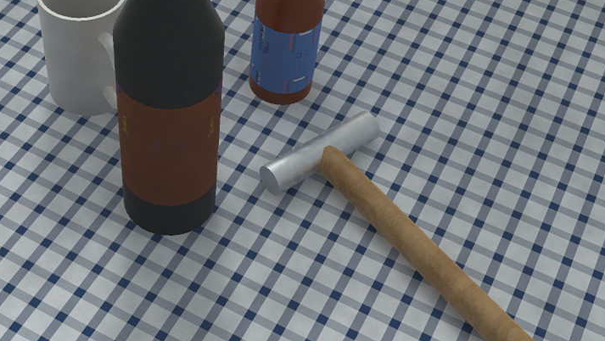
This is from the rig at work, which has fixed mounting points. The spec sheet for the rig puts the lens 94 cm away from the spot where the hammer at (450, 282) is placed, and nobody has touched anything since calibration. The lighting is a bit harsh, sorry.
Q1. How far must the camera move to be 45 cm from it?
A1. 49 cm

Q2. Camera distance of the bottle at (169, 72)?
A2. 78.8 cm

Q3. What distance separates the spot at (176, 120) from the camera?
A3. 83.7 cm

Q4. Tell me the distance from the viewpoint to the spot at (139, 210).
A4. 95.3 cm

